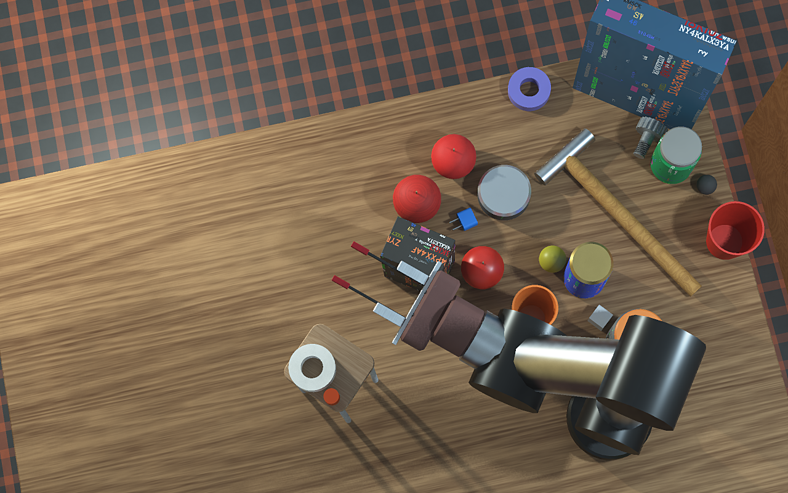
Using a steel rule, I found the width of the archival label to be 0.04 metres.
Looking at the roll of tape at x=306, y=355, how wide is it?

0.07 metres

